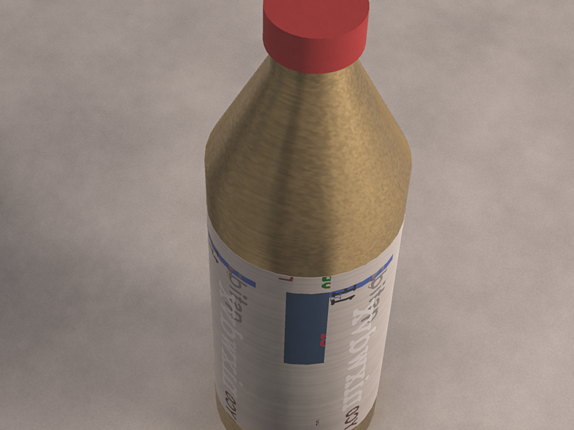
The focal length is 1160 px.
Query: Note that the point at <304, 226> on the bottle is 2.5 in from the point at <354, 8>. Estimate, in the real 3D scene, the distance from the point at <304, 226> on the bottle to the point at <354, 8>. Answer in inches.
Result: 2.5 in
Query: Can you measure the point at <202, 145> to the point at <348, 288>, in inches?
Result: Around 7.9 in
